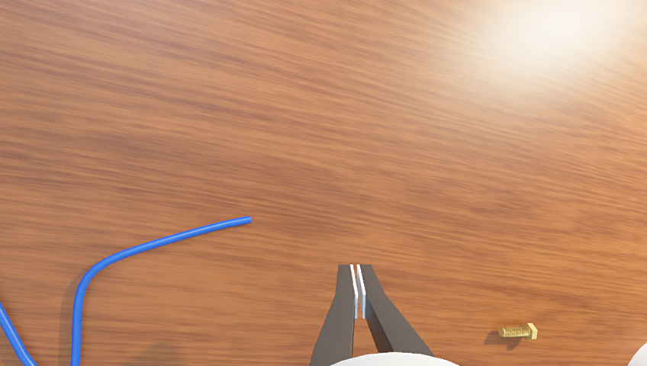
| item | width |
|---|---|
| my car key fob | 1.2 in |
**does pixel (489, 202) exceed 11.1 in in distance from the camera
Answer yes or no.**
No.

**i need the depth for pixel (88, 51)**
7 in.

